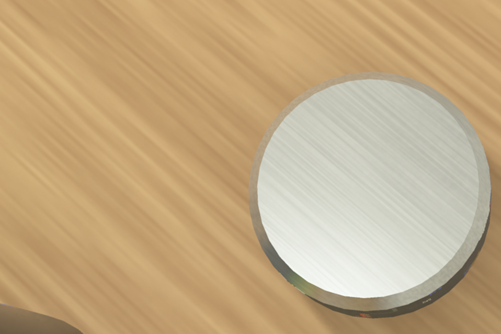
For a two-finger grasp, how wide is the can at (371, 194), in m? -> 0.084m.
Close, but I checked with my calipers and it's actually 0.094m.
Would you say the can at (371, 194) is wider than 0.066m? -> Yes.
